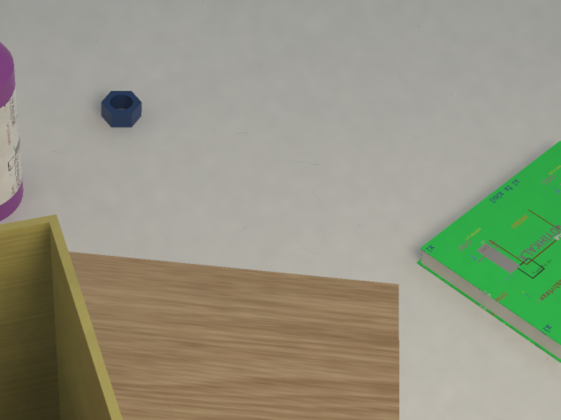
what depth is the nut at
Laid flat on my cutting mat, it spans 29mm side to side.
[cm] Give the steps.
Real size = 2.9 cm (as stated)
Opposite edges: (101, 109), (140, 109)
Size in the image = 140 - 101 = 39 px
Focal length ≈ 1350 px
Depth = focal length × real size / size in the image = 1350 × 2.9 / 39 = 100.4 cm
